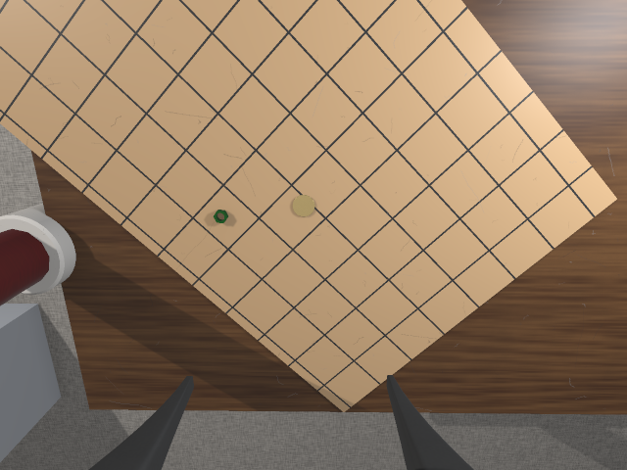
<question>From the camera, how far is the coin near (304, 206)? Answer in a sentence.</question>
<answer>The distance between the lens and the coin near (304, 206) is 0.391 m.</answer>
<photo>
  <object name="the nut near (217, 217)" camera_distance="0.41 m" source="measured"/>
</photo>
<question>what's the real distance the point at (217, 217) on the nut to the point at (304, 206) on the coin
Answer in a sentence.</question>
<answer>The segment joining the point at (217, 217) on the nut and the point at (304, 206) on the coin has a length of 0.096 m.</answer>
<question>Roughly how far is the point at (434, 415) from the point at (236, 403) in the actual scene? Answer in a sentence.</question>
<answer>Going straight from the point at (434, 415) to the point at (236, 403) covers 1.153 m.</answer>
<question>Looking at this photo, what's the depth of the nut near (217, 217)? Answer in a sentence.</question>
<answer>Measured from the camera, the nut near (217, 217) is 0.41 m away.</answer>
